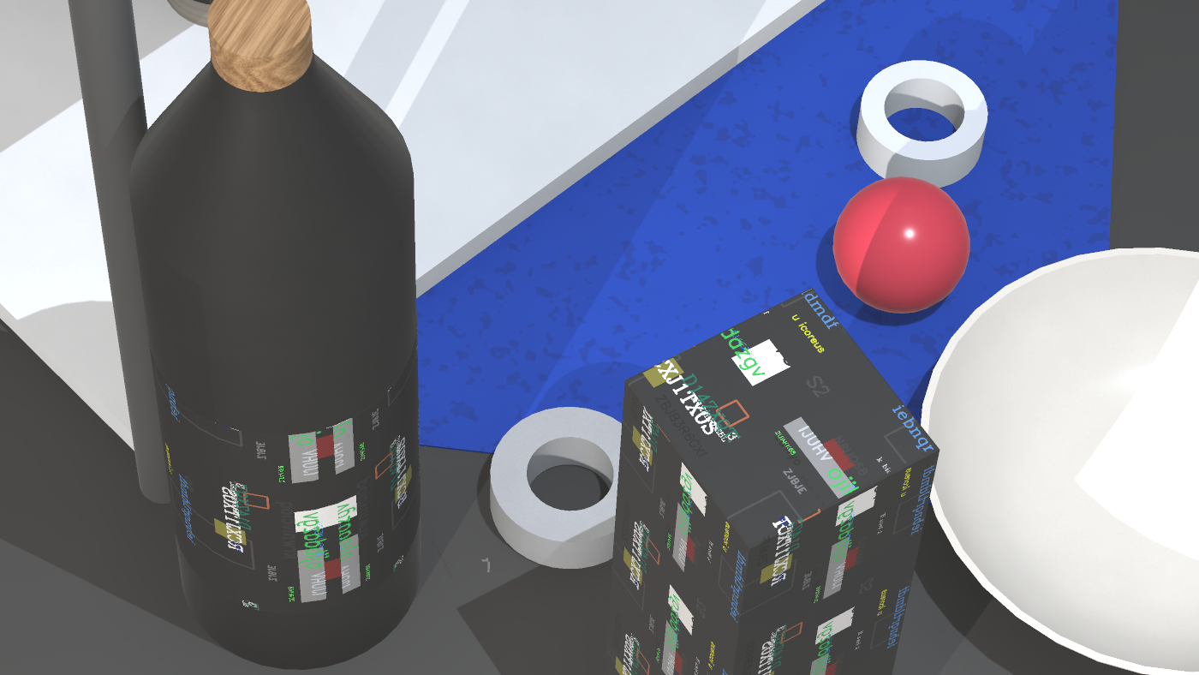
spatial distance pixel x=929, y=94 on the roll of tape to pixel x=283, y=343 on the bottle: 0.403 m
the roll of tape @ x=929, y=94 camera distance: 1.37 m
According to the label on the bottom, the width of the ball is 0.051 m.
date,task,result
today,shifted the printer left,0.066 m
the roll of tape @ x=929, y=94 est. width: 0.049 m
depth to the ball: 1.27 m
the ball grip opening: 0.051 m
